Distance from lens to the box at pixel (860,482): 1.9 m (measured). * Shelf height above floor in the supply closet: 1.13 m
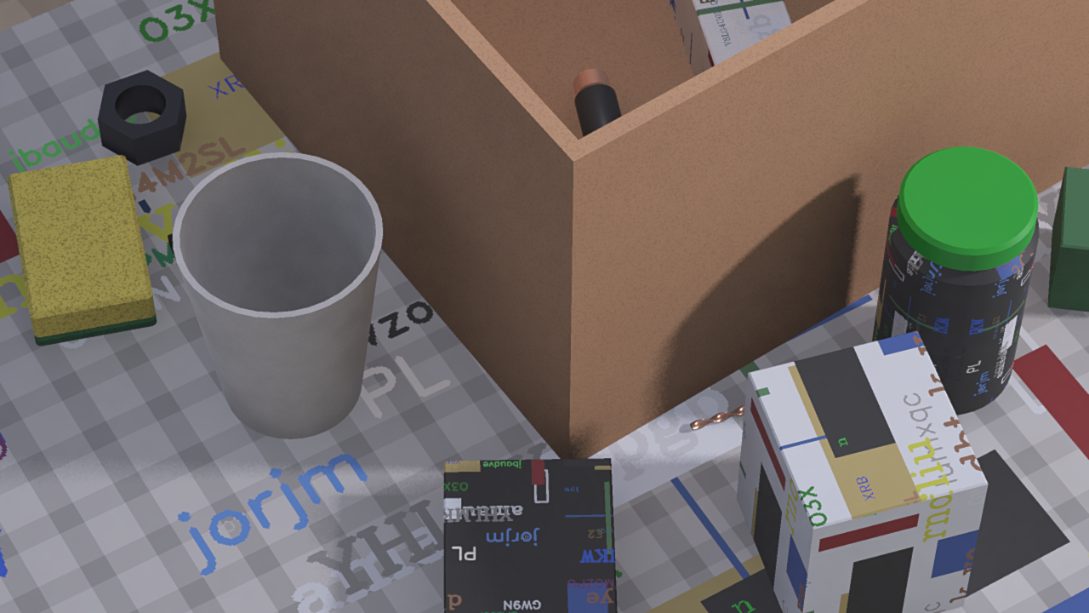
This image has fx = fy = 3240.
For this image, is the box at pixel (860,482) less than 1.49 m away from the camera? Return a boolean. false
